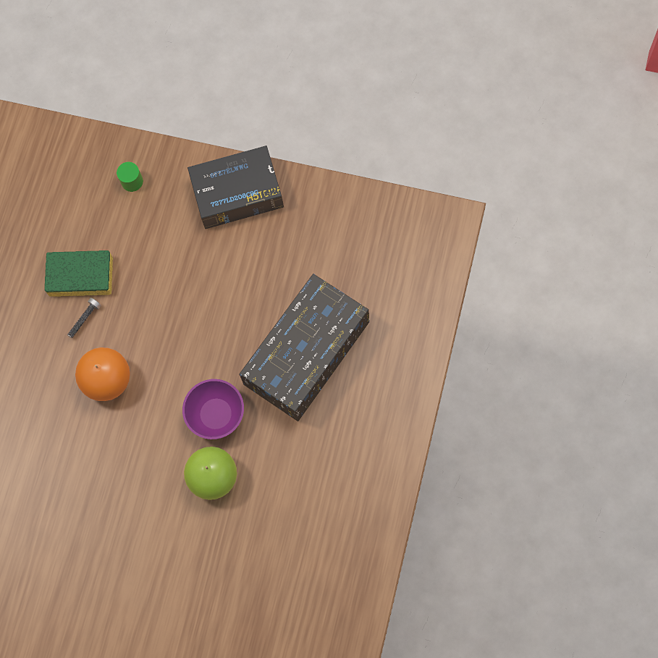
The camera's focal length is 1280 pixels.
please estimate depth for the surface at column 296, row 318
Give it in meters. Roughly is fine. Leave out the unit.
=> 1.8
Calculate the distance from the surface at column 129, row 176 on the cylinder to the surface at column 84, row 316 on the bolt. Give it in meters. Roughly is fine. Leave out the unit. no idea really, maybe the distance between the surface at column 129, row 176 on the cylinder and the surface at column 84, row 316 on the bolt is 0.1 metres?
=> 0.2
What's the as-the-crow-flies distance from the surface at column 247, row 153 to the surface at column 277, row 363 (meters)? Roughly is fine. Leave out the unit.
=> 0.3
